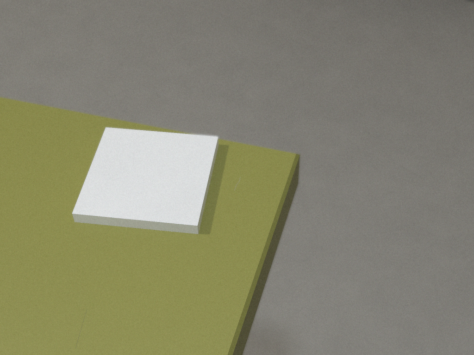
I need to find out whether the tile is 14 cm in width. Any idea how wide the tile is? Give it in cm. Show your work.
Depth: about 40.7 cm
Edges: (88, 173), (209, 185)
Span in the image = sqrt((209 - 88)^2 + (185 - 173)^2) = 122 px
Focal length: about 720 px
Physical span = depth * span in the image / focal length = 40.7 * 122 / 720 = 6.9 cm
